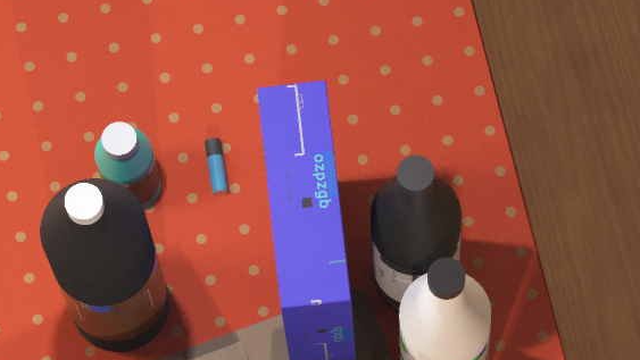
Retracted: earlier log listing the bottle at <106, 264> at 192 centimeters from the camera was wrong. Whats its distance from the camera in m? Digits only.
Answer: 2.45
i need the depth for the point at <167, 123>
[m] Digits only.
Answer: 2.75
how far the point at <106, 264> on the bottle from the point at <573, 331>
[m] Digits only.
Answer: 1.21
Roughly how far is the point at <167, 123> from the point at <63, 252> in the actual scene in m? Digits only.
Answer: 0.32
